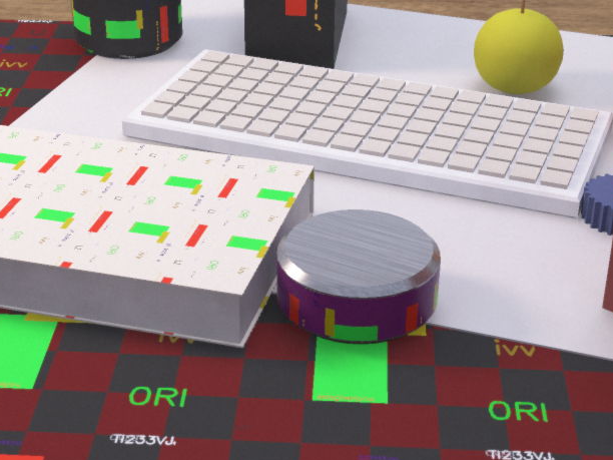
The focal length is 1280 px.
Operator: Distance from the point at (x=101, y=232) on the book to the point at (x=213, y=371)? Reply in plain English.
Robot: Measured in 3D, the distance from the point at (x=101, y=232) on the book to the point at (x=213, y=371) is 0.106 m.
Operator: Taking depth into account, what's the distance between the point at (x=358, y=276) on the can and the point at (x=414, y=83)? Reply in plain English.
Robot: As the crow flies, the point at (x=358, y=276) on the can to the point at (x=414, y=83) is 0.282 m.
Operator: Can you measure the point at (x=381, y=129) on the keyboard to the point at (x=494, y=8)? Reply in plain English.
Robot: Measured point to point, the point at (x=381, y=129) on the keyboard and the point at (x=494, y=8) are 2.099 m apart.
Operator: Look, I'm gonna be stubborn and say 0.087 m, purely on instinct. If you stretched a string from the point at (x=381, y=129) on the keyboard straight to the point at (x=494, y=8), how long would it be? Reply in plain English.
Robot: Measured point to point, the point at (x=381, y=129) on the keyboard and the point at (x=494, y=8) are 2.099 m apart.
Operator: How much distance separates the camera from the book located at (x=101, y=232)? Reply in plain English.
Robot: The book located at (x=101, y=232) sits 0.68 m from the camera.
